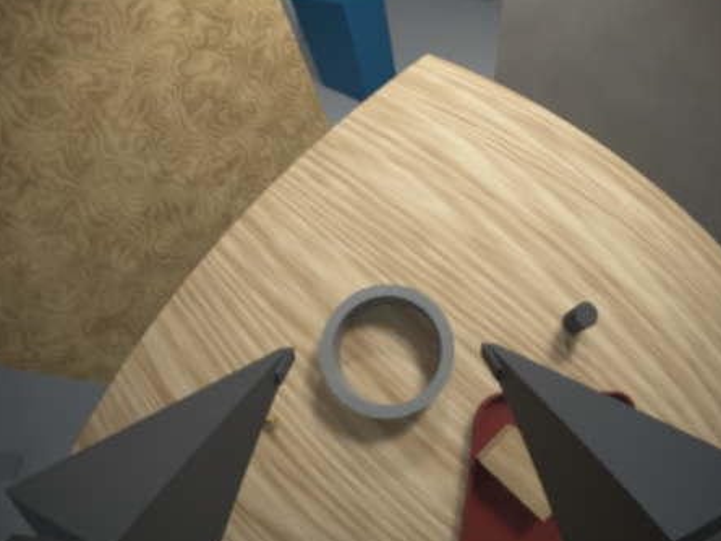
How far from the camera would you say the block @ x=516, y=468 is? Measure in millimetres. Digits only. 181
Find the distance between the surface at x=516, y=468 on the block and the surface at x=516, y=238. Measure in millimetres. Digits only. 176
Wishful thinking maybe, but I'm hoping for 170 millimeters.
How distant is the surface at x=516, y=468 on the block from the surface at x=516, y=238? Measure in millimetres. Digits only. 176
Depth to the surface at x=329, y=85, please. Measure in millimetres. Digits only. 1466
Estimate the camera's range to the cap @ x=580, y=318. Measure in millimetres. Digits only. 202
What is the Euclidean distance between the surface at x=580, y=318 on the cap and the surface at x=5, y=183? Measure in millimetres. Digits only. 684
